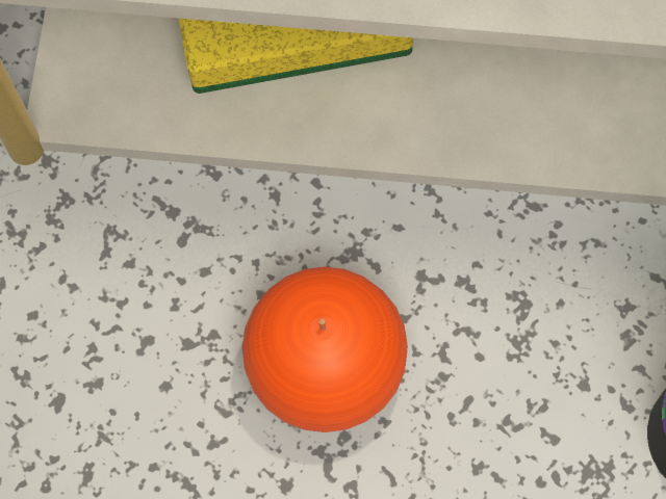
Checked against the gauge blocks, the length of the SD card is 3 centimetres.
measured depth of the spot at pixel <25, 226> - 77 centimetres
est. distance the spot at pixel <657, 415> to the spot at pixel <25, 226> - 32 centimetres
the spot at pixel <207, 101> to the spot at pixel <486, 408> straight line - 20 centimetres
